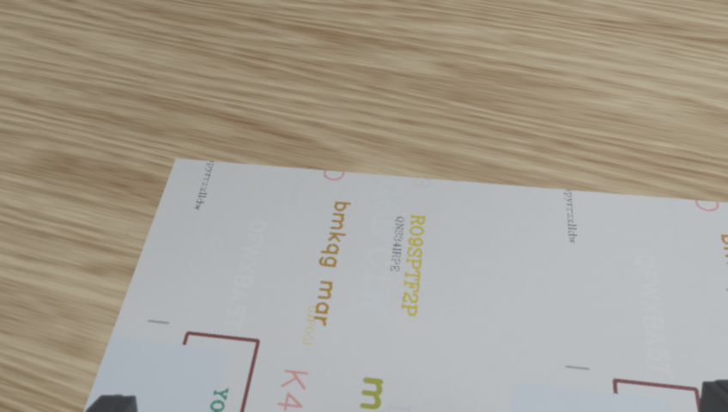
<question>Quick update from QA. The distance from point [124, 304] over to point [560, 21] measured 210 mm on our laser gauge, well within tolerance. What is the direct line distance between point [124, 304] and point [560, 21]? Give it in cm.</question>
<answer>21 cm</answer>
